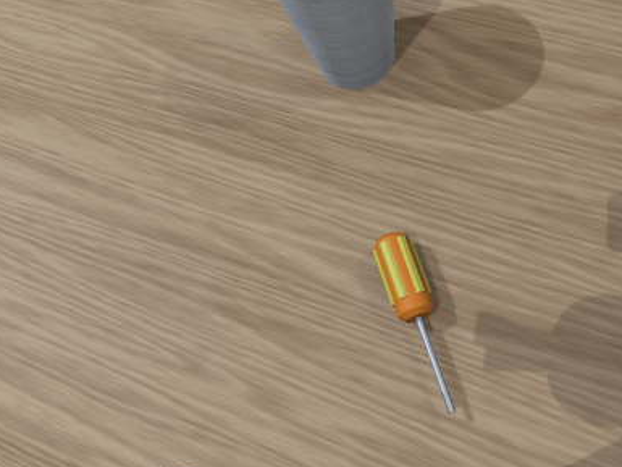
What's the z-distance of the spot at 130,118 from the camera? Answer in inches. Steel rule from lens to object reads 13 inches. 13 inches
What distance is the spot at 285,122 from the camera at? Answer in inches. 12 inches
